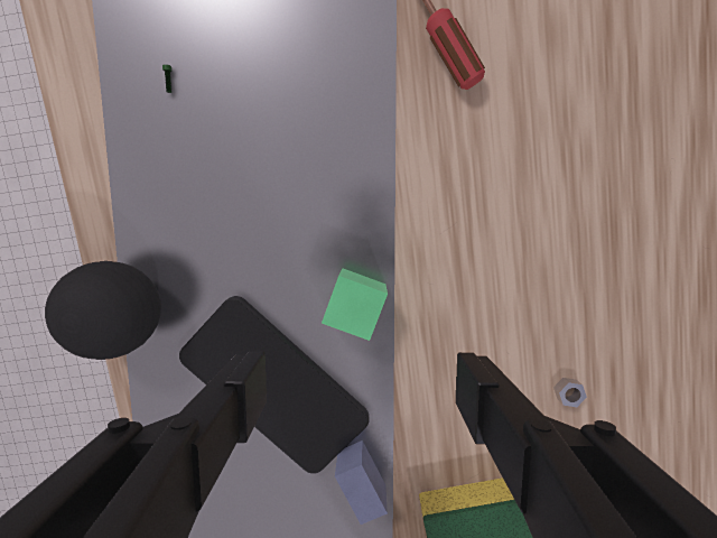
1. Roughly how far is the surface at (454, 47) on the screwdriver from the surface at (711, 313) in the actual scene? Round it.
about 29 cm
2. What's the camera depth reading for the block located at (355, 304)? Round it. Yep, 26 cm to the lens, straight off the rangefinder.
26 cm
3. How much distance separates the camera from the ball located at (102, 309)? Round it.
about 24 cm
